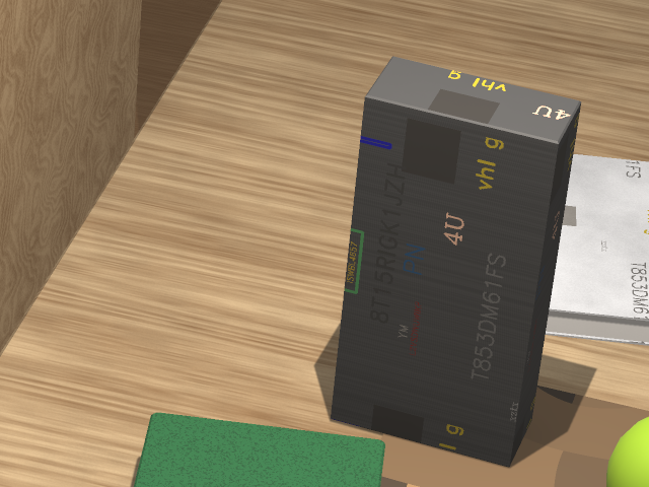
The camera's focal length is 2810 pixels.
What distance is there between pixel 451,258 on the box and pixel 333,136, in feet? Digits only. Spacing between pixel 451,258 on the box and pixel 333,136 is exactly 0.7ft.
0.7
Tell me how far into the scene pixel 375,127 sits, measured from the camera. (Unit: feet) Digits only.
2.9
